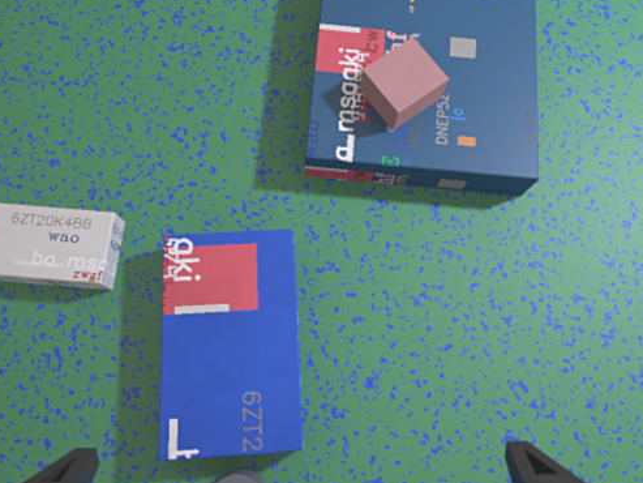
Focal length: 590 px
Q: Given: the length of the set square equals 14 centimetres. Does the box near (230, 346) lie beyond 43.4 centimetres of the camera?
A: nope
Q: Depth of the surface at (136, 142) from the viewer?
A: I'd estimate 39.6 centimetres.
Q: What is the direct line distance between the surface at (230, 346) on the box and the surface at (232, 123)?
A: approx 15.5 centimetres
